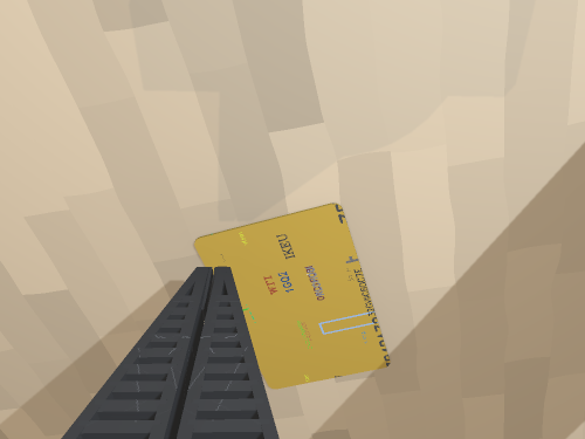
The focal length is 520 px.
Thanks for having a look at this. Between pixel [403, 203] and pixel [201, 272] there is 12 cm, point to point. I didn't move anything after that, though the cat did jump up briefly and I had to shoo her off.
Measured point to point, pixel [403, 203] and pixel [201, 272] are 12 cm apart.
